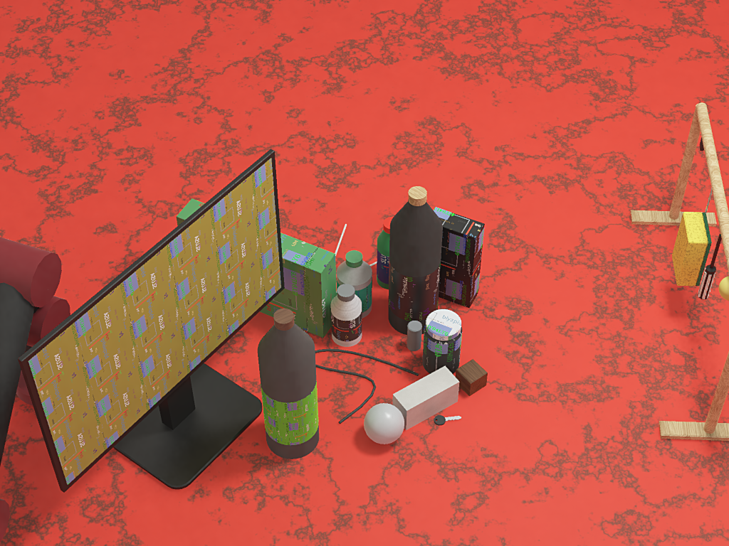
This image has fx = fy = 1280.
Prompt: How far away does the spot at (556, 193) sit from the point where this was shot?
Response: It's 2.52 meters away.

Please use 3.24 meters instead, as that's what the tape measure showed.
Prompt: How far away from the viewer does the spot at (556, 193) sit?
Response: The stated value is 3.24 meters.

